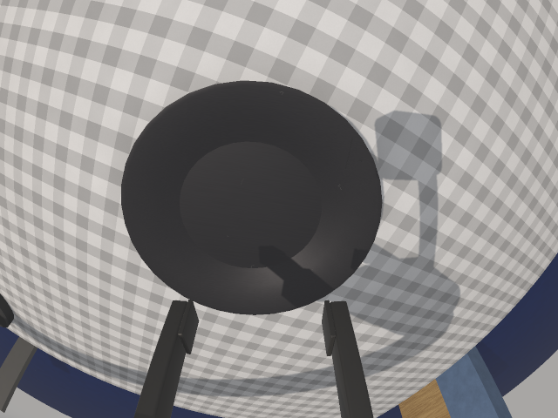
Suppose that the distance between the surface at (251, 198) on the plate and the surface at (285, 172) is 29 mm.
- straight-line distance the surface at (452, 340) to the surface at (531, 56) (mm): 346
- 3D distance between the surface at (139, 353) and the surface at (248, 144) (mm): 296
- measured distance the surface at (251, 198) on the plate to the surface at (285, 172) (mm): 29
